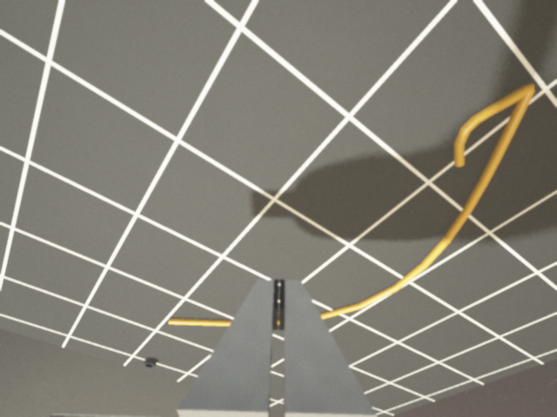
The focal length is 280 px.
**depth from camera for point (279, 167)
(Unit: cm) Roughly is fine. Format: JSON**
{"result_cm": 14}

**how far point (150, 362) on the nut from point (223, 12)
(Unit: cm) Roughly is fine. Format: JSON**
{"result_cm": 28}

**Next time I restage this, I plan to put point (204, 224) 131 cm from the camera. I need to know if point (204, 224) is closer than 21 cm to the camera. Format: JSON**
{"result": true}

